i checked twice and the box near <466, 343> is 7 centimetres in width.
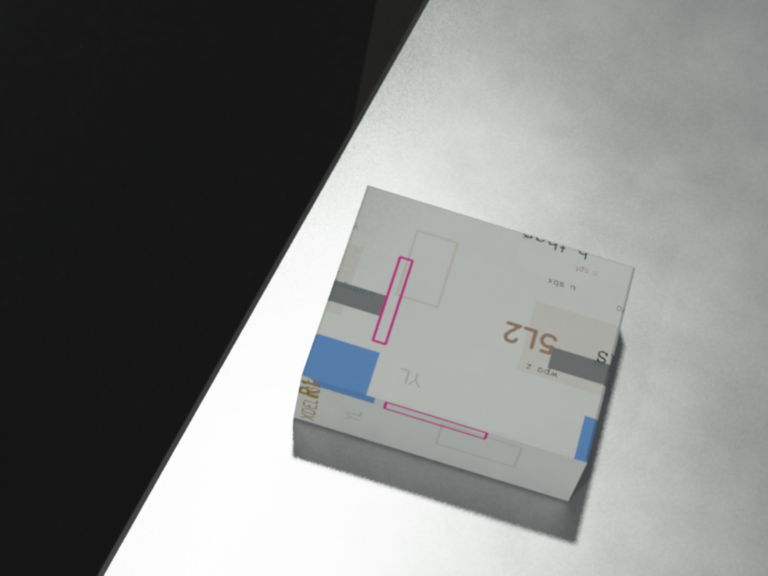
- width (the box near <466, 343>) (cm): 7
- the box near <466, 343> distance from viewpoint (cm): 48
